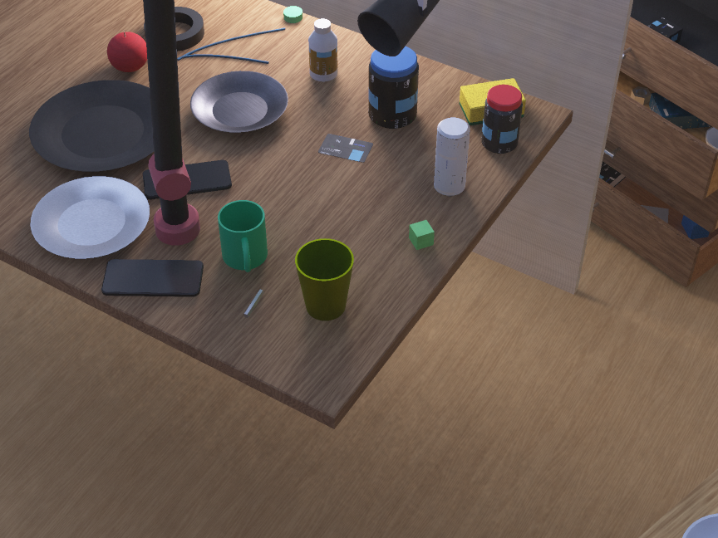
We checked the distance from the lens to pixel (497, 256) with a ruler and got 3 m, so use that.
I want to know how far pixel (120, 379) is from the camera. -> 2.76 m
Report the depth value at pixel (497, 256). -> 3 m
